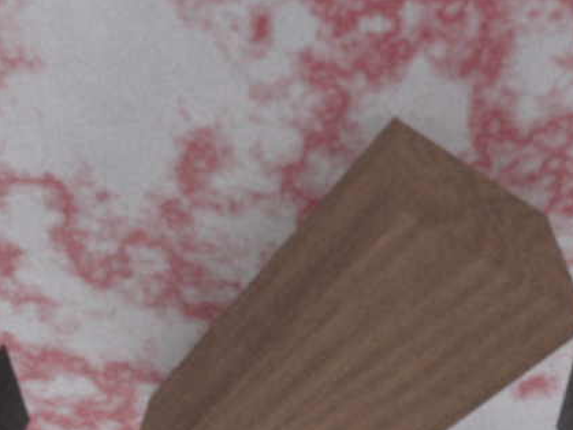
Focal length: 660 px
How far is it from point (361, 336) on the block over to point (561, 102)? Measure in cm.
5.1cm

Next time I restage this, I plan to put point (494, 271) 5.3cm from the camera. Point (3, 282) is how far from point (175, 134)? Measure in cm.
5.7cm

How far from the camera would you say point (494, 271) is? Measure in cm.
9.5cm

